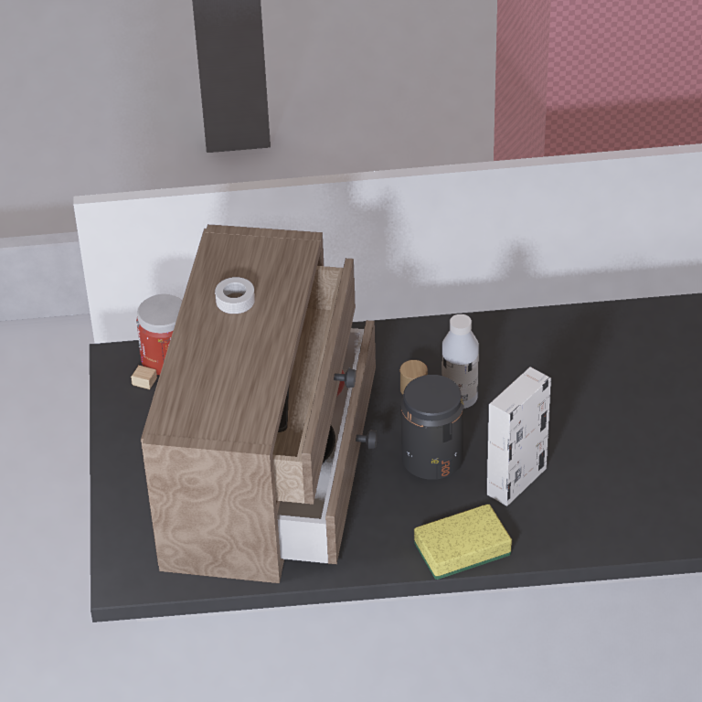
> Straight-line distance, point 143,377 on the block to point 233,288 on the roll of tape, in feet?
Around 1 foot, point to point.
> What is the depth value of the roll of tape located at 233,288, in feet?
Around 9.7 feet.
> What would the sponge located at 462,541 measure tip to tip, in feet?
Looks like 0.4 feet.
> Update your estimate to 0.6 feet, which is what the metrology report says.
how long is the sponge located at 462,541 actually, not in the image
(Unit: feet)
0.6 feet.
